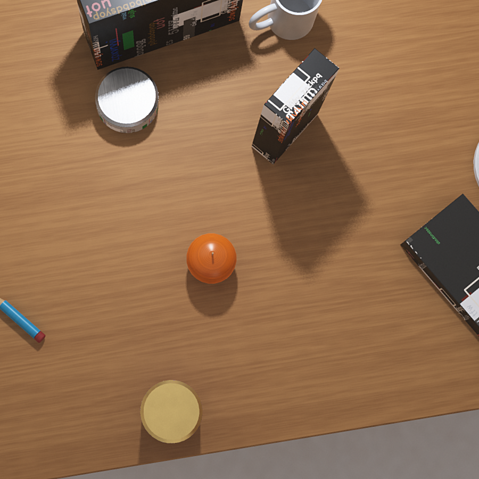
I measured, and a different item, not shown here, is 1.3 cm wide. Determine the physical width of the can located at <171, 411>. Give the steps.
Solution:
Distance from the camera ≈ 117.6 cm
Edge pixels: (140, 411), (202, 411)
Size in the image = 202 - 140 = 62 px
Focal length ≈ 990 px
Physical size = distance from the camera × size in the image / focal length = 117.6 × 62 / 990 = 7.4 cm
